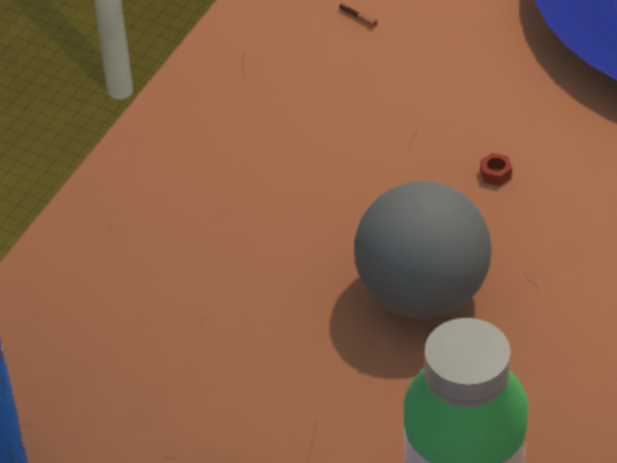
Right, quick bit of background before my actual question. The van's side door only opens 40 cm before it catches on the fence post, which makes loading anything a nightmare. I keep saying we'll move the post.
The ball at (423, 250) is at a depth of 86 cm.
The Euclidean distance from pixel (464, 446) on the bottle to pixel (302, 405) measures 12 cm.
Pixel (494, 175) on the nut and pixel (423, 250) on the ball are 10 cm apart.
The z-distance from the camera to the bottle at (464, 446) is 76 cm.
